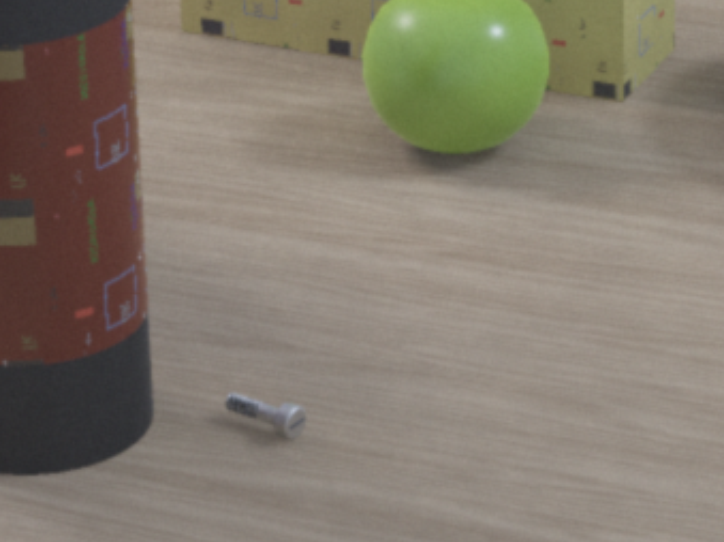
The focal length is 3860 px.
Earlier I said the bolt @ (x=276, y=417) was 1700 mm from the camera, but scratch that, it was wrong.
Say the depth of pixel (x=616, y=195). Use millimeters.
~1417 mm
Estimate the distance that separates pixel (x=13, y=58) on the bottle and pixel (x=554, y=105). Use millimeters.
~362 mm
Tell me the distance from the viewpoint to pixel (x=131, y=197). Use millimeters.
~1225 mm
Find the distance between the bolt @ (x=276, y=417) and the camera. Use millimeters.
~1254 mm
